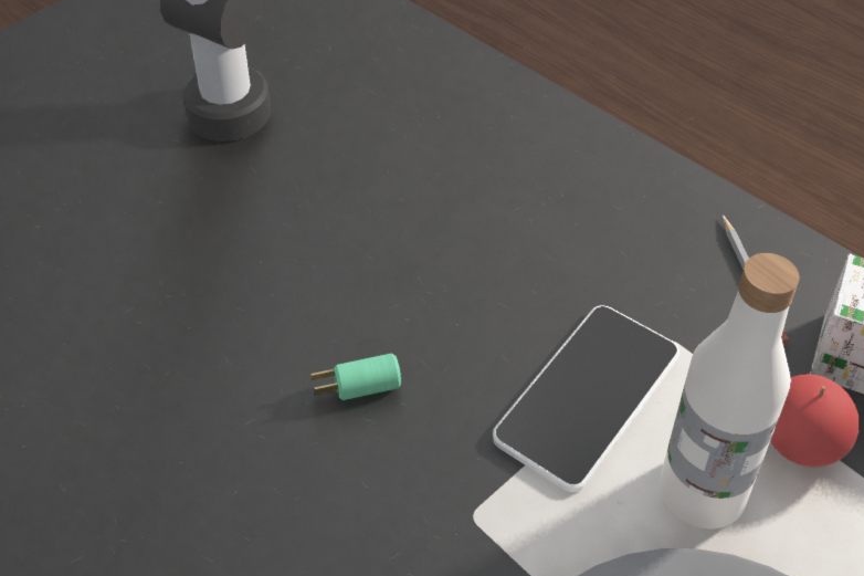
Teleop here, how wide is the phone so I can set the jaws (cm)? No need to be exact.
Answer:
7
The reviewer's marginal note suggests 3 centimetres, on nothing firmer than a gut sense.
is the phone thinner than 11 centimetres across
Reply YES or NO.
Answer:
YES
